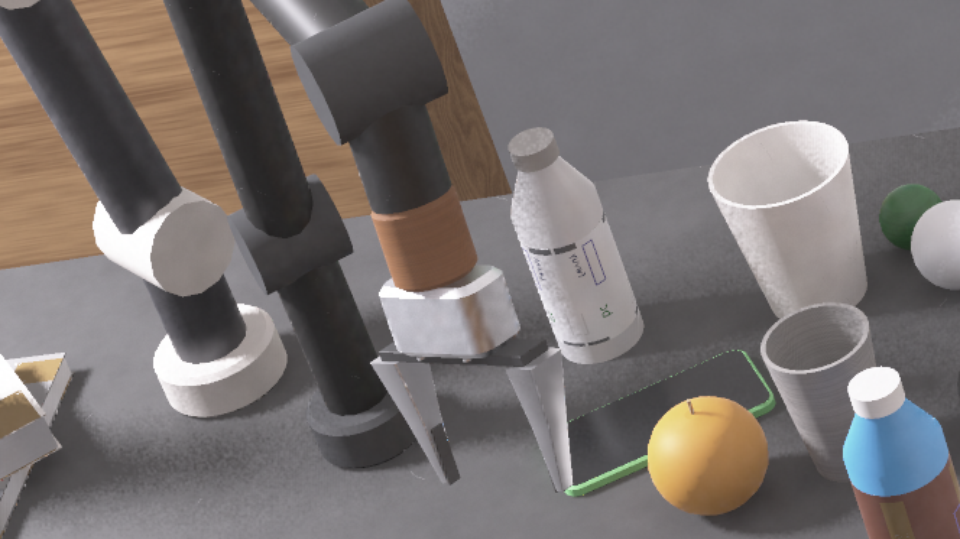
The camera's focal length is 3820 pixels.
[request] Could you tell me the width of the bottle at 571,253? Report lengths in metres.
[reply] 0.06
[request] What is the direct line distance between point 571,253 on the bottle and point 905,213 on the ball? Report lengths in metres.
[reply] 0.22
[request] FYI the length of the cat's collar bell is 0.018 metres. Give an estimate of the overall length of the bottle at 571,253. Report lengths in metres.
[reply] 0.17
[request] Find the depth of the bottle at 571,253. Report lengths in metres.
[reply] 2.43
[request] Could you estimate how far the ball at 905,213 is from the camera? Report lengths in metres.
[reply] 2.45
